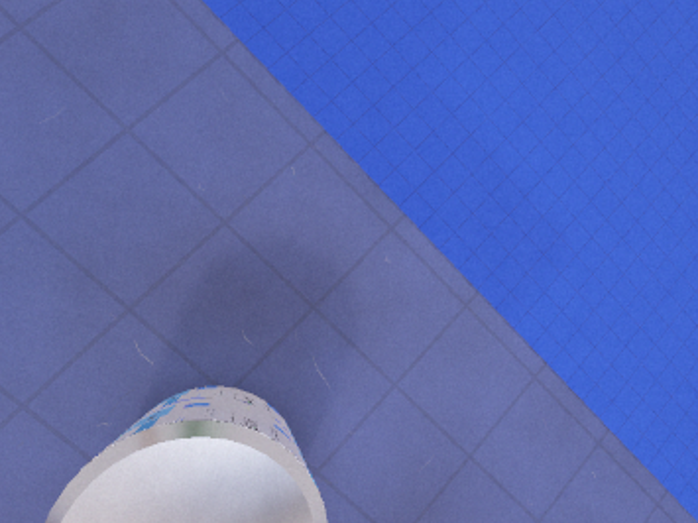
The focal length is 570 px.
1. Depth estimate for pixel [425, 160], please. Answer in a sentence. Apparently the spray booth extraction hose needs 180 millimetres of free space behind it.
Pixel [425, 160] has a depth from the camera of 1004 millimetres.
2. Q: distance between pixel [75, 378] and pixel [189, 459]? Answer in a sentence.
Between pixel [75, 378] and pixel [189, 459], the distance is 123 millimetres.
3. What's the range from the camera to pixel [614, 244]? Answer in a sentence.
Along the camera's viewing axis, pixel [614, 244] is 1052 millimetres out.
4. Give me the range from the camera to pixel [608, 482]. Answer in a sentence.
The depth of pixel [608, 482] is 292 millimetres.
